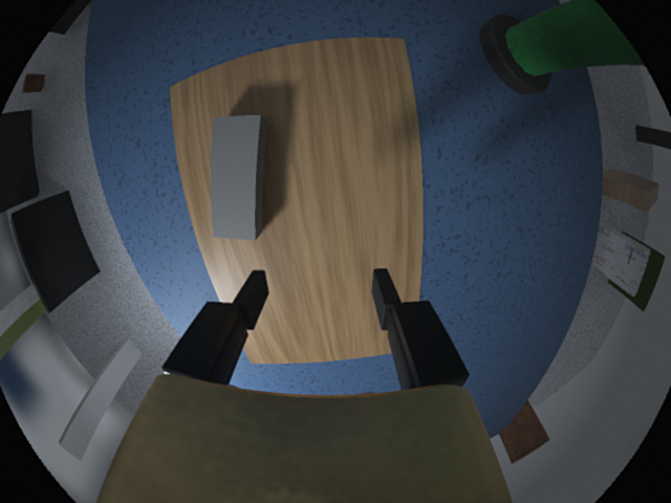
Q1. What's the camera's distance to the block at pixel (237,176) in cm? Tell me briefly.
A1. Estimated at 14.7 cm.

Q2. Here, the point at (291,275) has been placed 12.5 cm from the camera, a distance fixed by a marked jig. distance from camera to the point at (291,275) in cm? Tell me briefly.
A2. The stated value is 12.5 cm.

